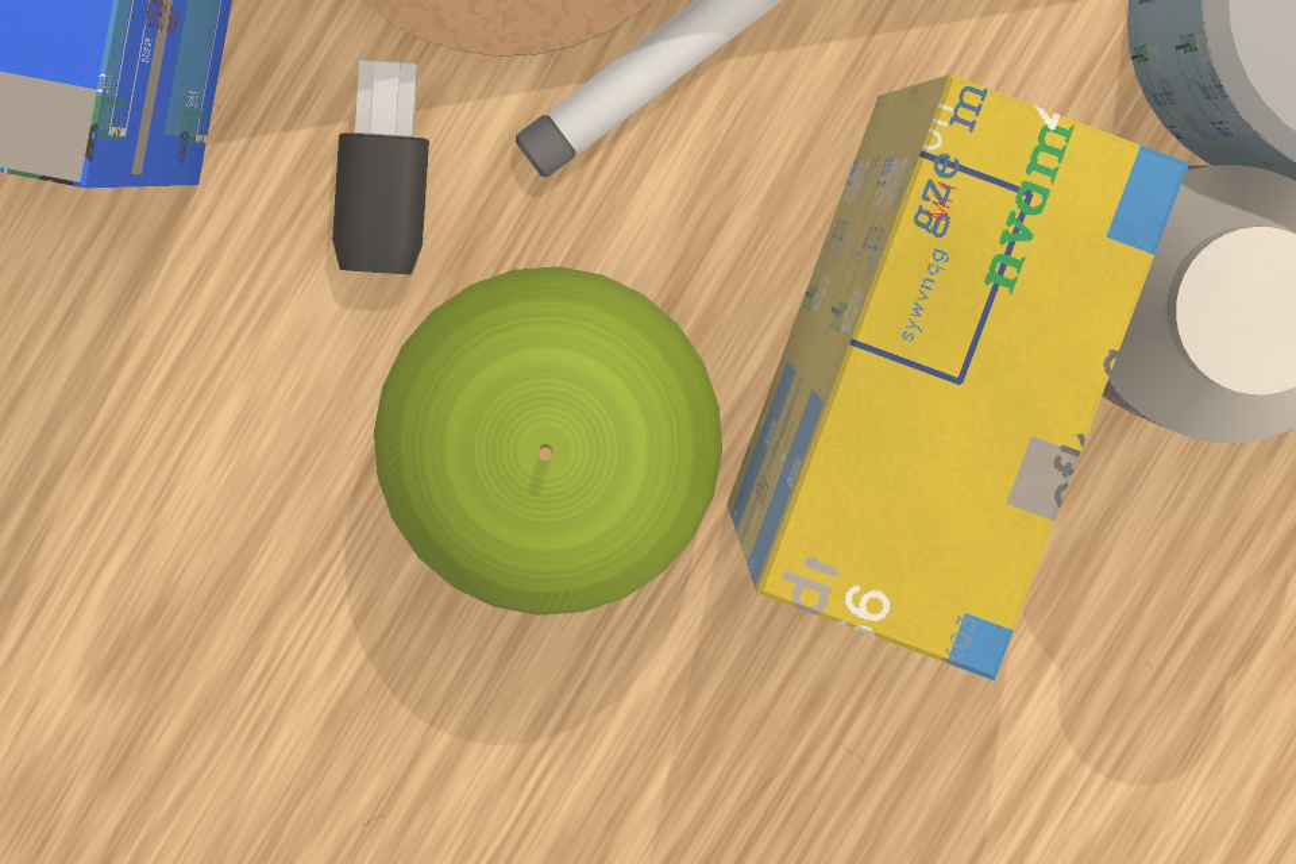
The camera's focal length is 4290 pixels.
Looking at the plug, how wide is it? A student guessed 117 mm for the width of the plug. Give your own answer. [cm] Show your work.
Depth ≈ 87.0 cm
Endpoints: (338, 164), (427, 169)
Size in the image = √((427 - 338)² + (169 - 164)²) = 89 px
Real size = depth · size in the image / focal length = 87.0 · 89 / 4290 = 1.8 cm
